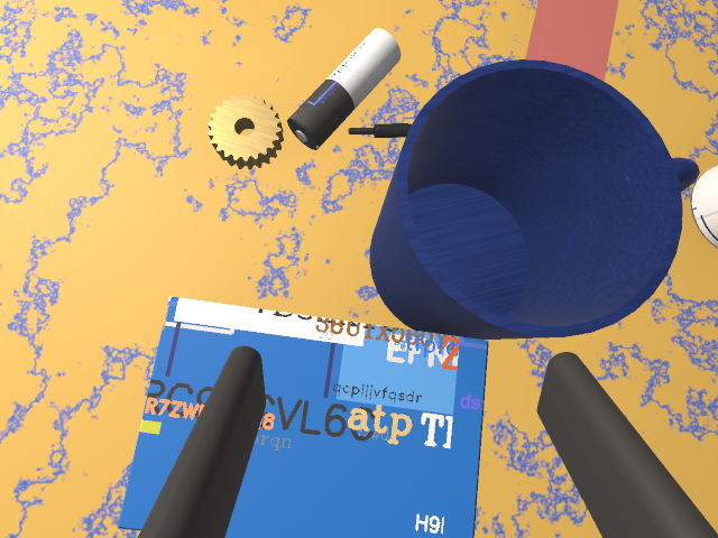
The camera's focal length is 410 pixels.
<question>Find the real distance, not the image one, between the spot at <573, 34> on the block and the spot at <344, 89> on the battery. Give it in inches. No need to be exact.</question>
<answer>I'd say 5 inches.</answer>
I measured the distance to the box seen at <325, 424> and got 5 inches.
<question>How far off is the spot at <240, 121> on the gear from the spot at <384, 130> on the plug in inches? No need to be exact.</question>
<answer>I get 3 inches.</answer>
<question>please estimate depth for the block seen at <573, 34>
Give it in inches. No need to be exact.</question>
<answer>8 inches from the camera.</answer>
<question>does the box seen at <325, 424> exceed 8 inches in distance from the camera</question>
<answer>no</answer>
